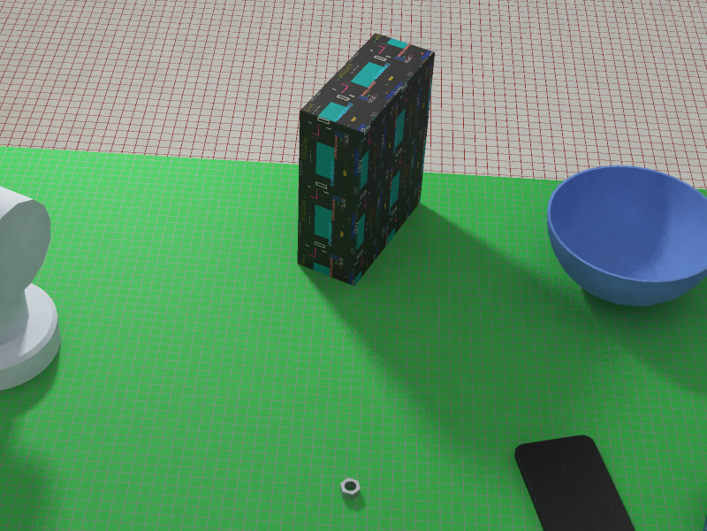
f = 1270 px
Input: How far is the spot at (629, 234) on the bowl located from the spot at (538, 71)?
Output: 1585 mm
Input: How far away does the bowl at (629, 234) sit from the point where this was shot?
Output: 1363 mm
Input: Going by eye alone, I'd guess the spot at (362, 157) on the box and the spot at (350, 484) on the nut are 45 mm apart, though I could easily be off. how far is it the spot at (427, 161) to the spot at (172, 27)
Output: 741 mm
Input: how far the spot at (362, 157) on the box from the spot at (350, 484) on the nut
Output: 303 mm
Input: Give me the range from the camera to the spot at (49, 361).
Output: 1202 mm
